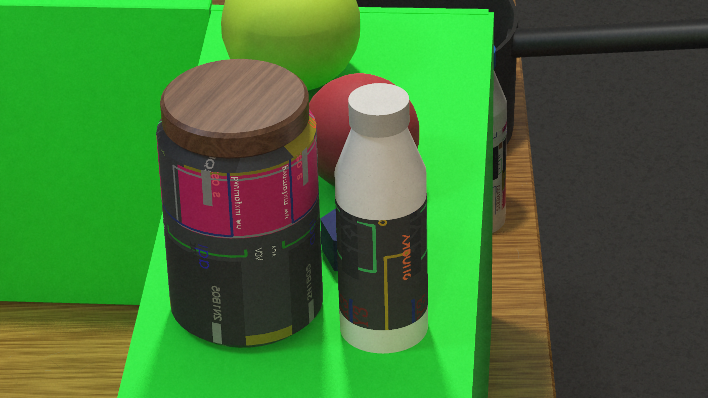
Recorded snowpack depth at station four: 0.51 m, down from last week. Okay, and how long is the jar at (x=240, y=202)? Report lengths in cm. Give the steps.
Distance from the camera ≈ 128.8 cm
Edges: (233, 59), (245, 347)
Size in pixels = √((245 - 233)² + (347 - 59)²) = 288 px
Focal length ≈ 2510 px
Actual size = distance from the camera · size in pixels / focal length = 128.8 · 288 / 2510 = 14.8 cm
